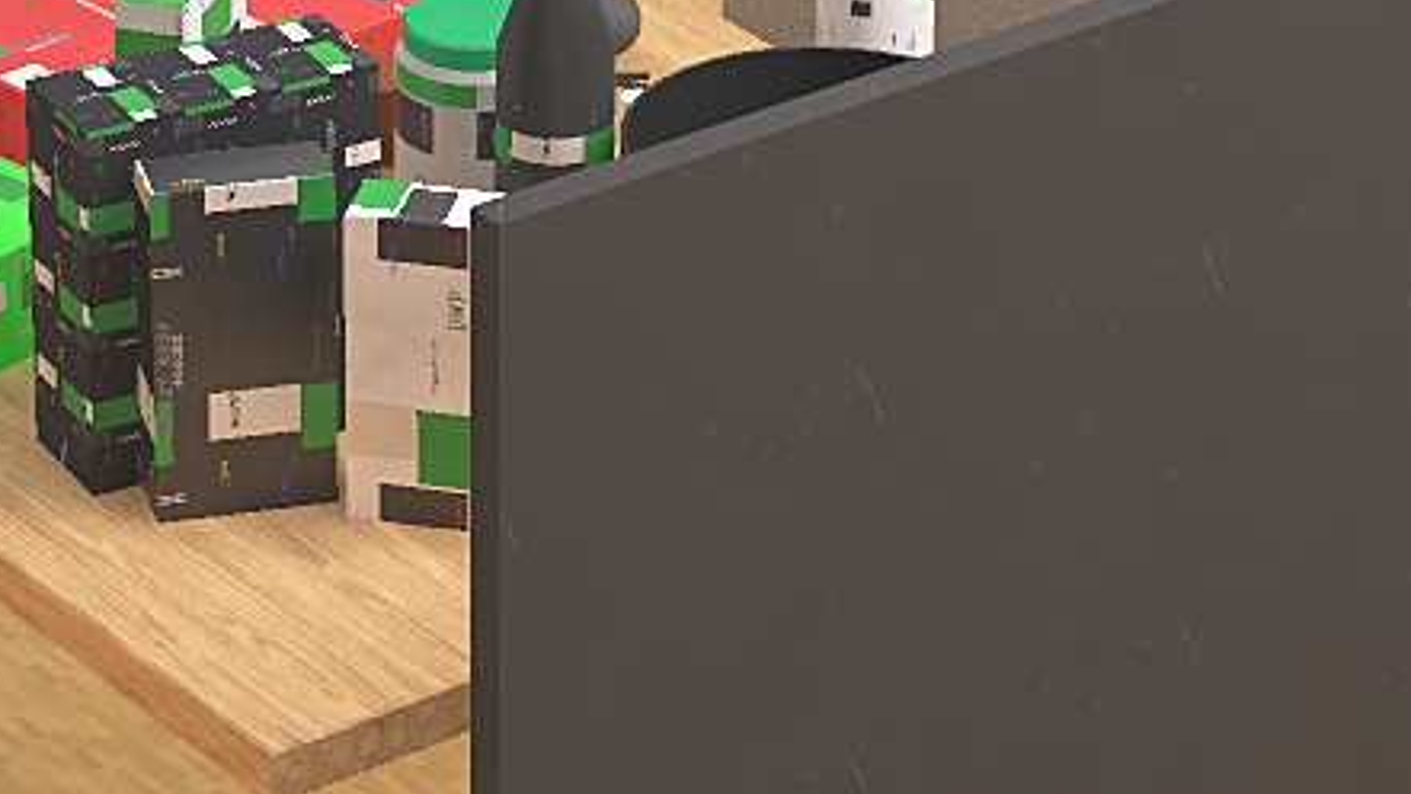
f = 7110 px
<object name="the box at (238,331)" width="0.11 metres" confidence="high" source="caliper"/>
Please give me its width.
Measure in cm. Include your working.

Real size = 11.0 cm (given)
There's nothing to calculate: the width is 11.0 cm.
